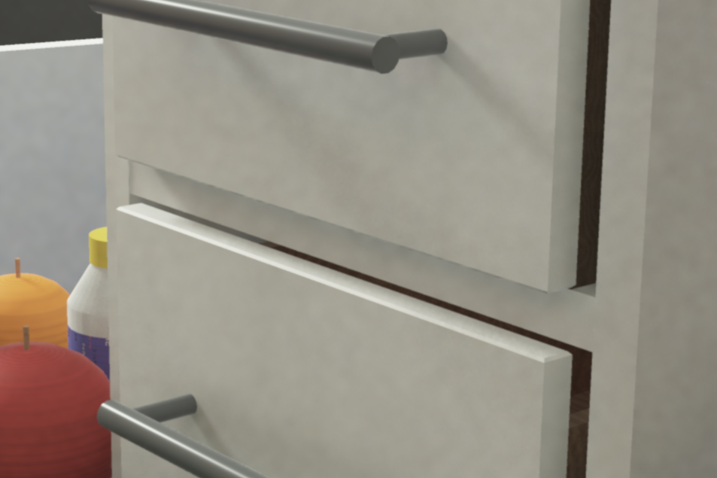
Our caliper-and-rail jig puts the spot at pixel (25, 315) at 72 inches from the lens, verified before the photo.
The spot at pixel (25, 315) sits 72 inches from the camera.
